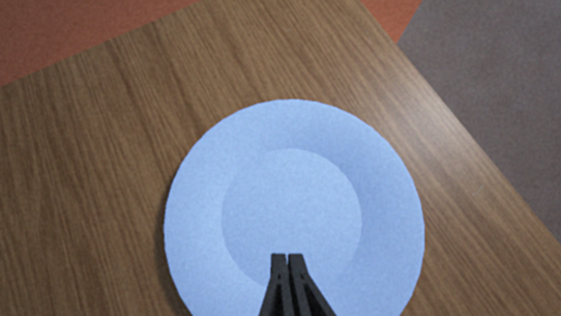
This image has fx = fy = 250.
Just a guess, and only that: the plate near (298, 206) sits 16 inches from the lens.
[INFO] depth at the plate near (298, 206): 9 inches.
